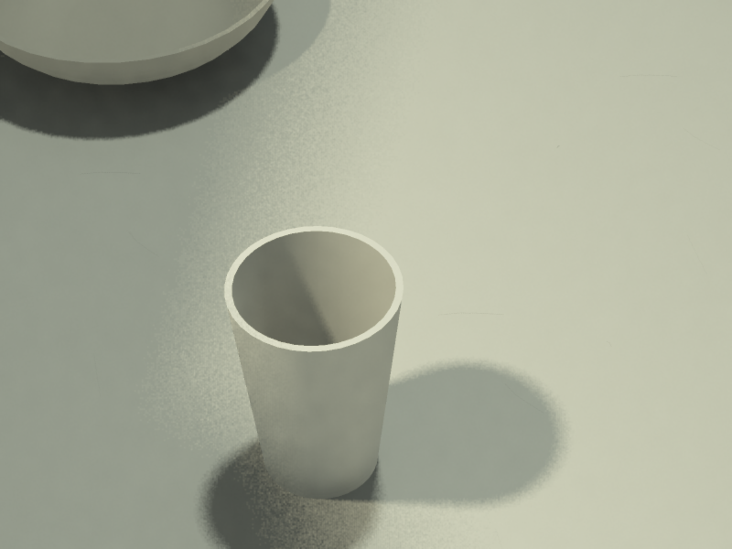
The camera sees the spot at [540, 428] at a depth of 81 centimeters.
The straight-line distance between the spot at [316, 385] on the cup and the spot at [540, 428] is 13 centimeters.
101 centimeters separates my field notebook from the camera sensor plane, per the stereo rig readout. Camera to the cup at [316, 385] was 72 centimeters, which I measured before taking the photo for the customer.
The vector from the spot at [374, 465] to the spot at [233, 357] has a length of 9 centimeters.
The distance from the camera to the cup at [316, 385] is 72 centimeters.
